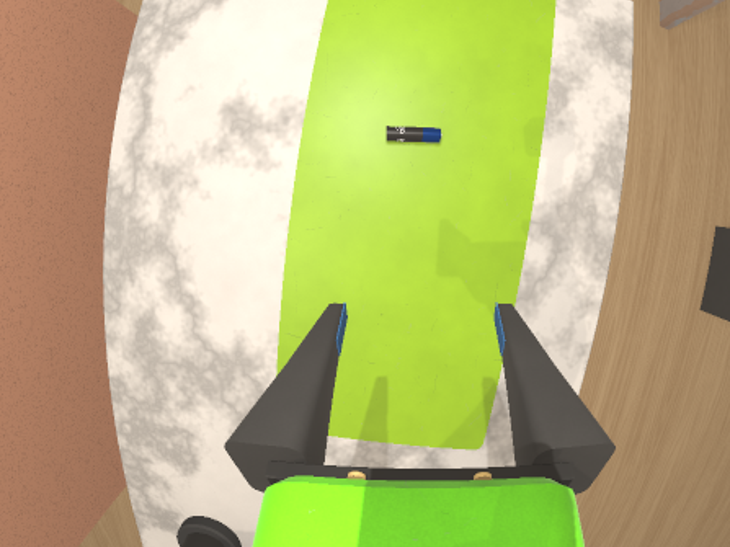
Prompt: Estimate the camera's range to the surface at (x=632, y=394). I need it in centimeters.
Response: approx. 138.4 centimeters

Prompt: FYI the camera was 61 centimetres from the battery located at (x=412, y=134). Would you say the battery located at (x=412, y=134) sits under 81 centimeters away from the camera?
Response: yes

